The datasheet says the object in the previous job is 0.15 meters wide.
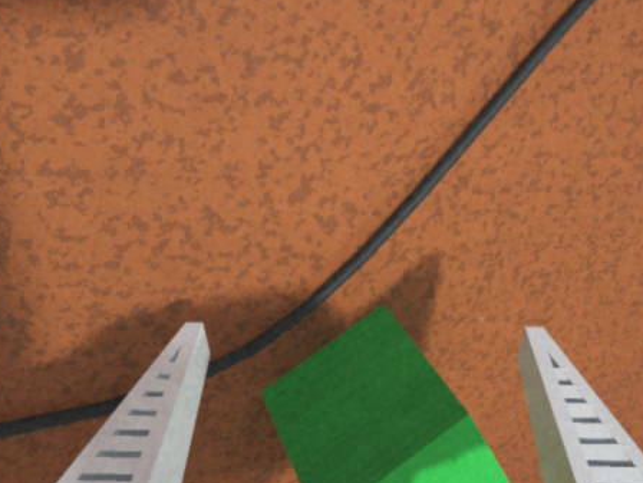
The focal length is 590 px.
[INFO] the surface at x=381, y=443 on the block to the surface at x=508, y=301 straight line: 0.075 meters.
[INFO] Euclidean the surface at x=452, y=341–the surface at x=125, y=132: 0.124 meters.
